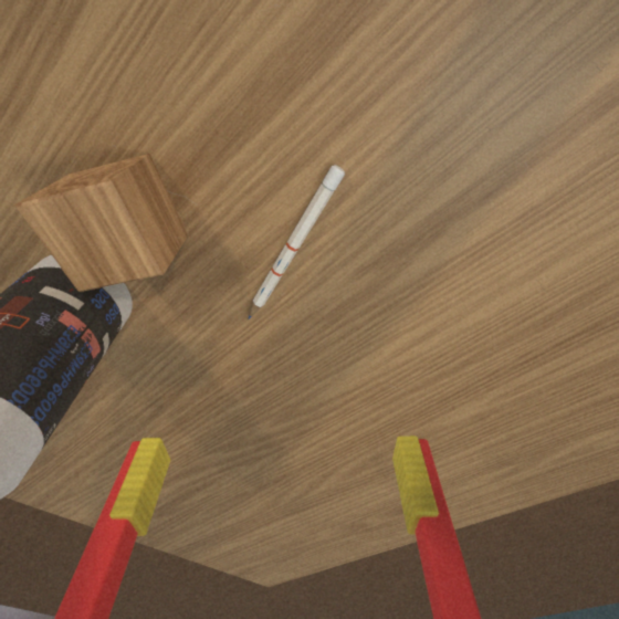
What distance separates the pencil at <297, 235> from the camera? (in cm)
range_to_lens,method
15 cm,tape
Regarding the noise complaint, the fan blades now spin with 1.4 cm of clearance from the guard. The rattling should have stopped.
The camera sees the pencil at <297, 235> at a depth of 15 centimetres.
